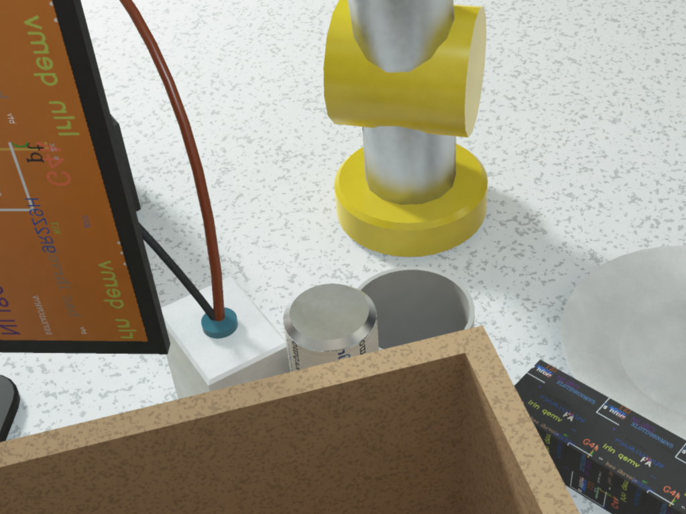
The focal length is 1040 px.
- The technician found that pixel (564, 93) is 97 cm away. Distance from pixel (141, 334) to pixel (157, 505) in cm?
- 13.6 cm.
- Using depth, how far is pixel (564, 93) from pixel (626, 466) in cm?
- 45.6 cm.
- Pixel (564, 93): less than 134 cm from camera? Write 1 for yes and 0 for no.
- 1
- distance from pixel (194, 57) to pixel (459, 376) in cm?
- 68.8 cm.
